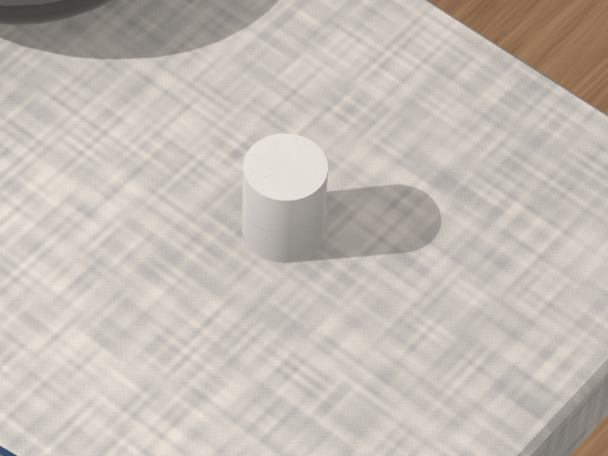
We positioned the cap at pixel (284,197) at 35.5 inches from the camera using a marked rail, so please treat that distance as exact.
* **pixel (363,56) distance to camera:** 38.8 inches
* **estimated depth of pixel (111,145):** 37.7 inches
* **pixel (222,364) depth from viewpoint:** 35.6 inches
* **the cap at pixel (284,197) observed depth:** 35.5 inches
